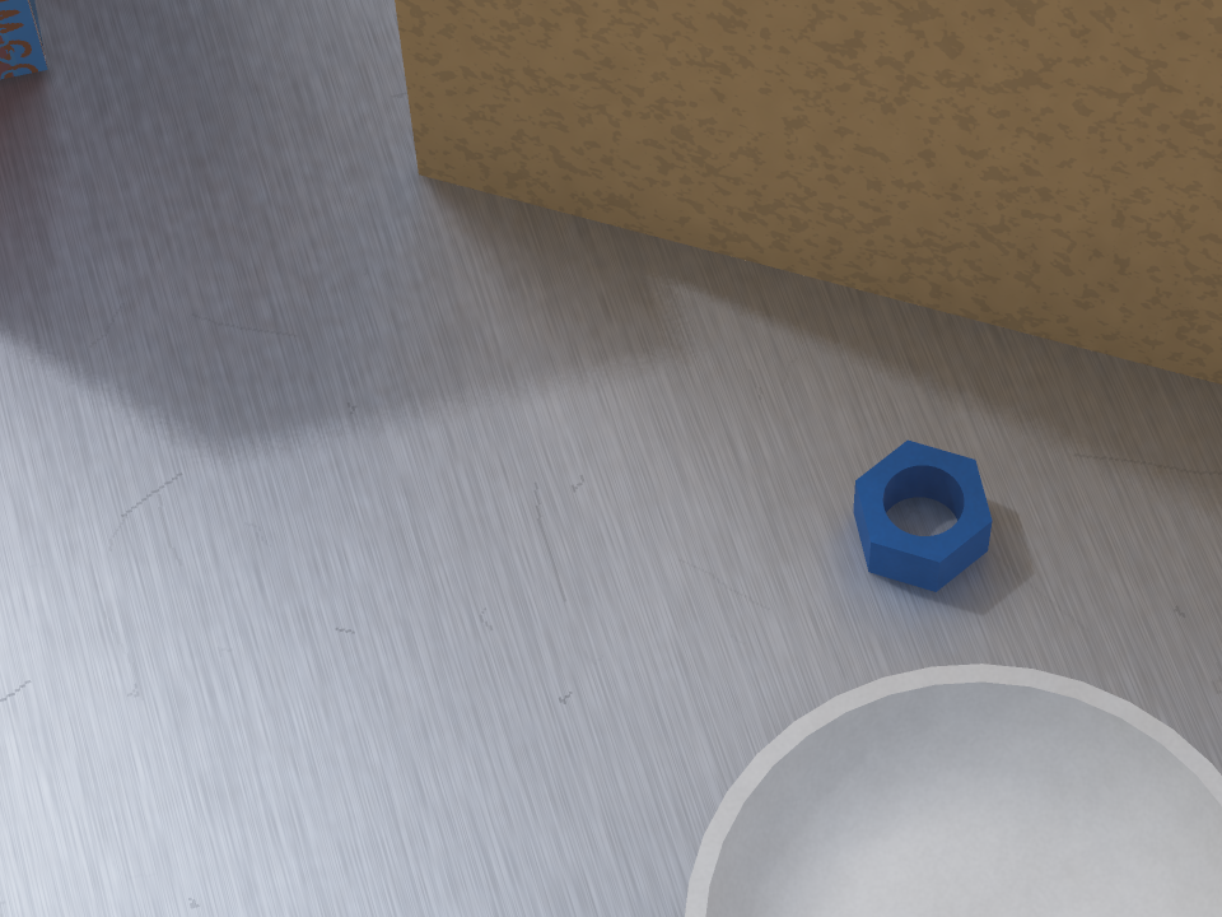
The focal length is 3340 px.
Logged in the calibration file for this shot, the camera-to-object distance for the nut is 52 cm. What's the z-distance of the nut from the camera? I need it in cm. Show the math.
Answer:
Depth ≈ 52.0 cm (given)
There's nothing to calculate: the depth is 52.0 cm.
